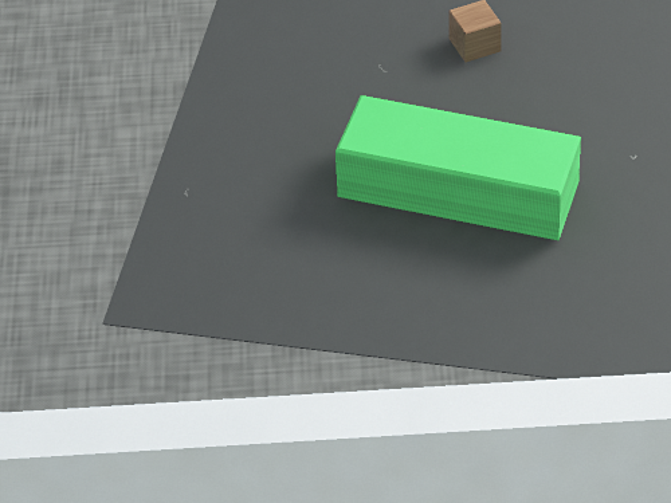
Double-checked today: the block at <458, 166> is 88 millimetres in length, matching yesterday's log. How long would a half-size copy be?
That comes to 44 millimetres.
